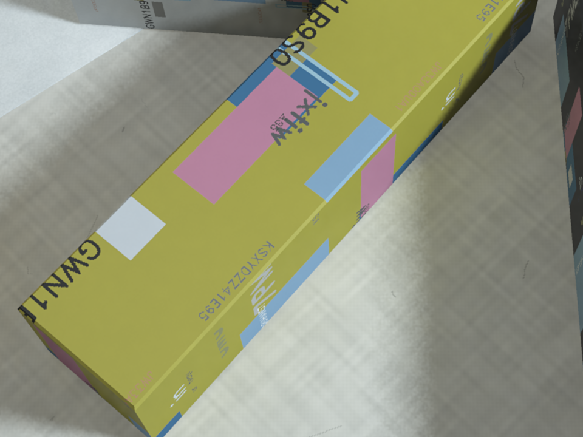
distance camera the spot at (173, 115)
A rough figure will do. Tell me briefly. Roughly 40 cm from the viewpoint.
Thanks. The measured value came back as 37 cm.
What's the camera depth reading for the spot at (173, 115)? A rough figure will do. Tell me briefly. Depth: 37 cm.
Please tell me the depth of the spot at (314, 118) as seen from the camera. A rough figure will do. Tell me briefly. 33 cm from the camera.
